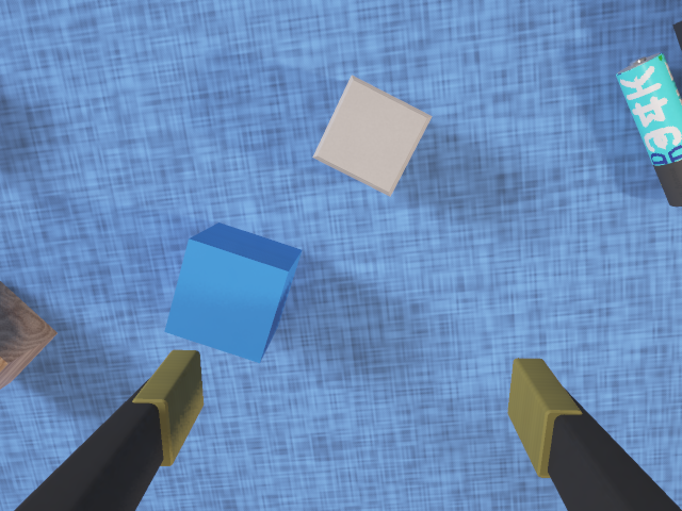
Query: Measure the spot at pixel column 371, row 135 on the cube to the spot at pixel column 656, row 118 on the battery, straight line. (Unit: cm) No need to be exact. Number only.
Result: 9
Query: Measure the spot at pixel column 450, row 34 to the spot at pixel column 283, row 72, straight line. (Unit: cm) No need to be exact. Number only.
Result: 6
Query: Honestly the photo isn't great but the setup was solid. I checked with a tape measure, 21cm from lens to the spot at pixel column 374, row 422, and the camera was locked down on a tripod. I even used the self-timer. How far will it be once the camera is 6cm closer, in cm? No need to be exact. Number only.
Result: 15
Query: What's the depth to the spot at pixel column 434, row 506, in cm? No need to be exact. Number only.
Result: 22
